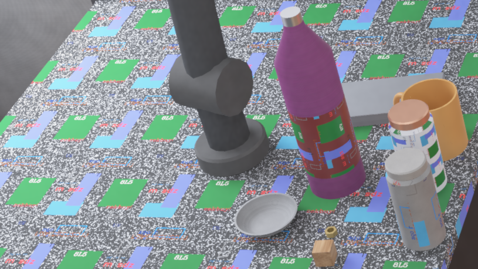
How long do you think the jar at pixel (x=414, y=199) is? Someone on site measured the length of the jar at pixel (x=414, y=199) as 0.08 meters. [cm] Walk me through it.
Physical size ≈ 8.0 cm (as stated)
No estimate is needed, so the answer is 8.0 cm.
